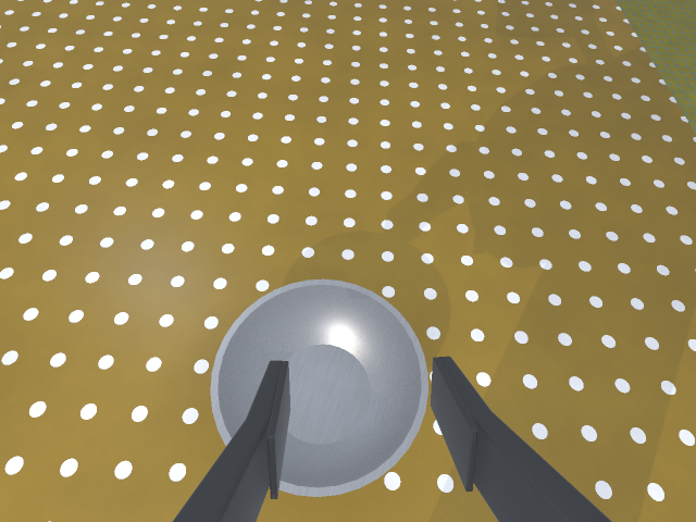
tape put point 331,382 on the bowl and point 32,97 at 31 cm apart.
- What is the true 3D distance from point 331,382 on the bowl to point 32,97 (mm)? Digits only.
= 310
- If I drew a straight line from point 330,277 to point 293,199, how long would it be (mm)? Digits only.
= 63
